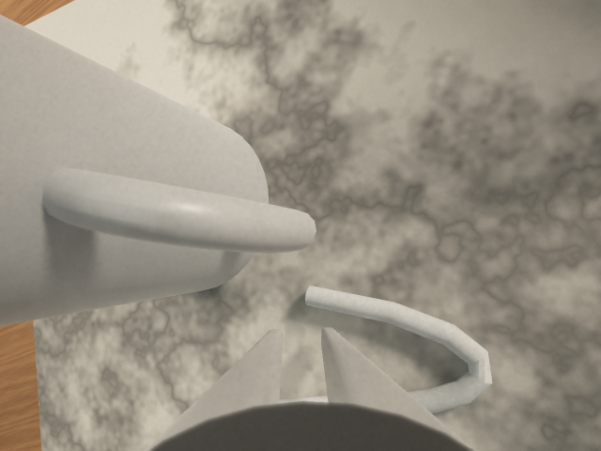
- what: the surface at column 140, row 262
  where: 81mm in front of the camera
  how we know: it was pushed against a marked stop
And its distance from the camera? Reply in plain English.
81mm, going by the figure you gave.
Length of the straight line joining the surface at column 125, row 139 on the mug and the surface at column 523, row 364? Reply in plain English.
It comes to 99mm.
